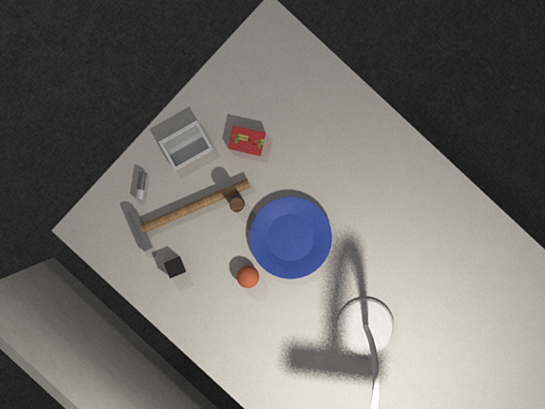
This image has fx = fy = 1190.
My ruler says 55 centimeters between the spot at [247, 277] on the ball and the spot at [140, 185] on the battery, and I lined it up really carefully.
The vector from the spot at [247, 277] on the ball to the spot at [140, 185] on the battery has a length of 55 centimeters.
